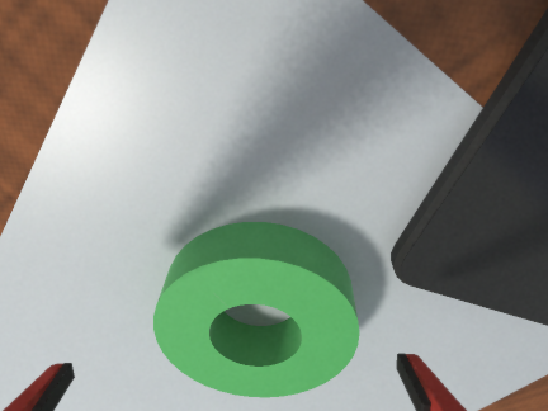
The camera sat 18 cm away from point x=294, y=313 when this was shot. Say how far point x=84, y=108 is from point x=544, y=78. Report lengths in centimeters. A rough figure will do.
16 cm.
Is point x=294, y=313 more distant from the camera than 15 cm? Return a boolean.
True
